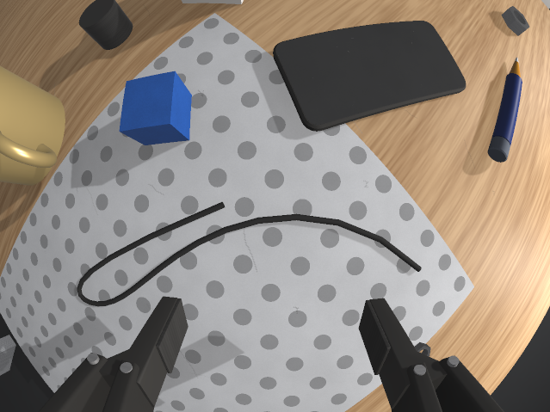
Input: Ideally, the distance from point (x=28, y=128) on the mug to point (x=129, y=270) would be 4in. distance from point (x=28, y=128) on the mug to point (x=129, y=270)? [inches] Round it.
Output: 5
